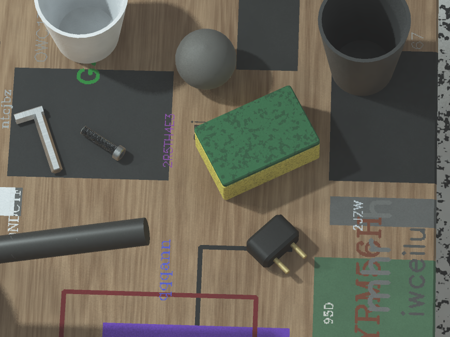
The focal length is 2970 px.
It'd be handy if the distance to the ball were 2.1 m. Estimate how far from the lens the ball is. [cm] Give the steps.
Actual size ~ 5.0 cm
Endpoints: (175, 59), (236, 59)
Apparent size = 236 - 175 = 61 px
Distance = focal length * actual size / apparent size = 2970 * 5.0 / 61 = 243.4 cm
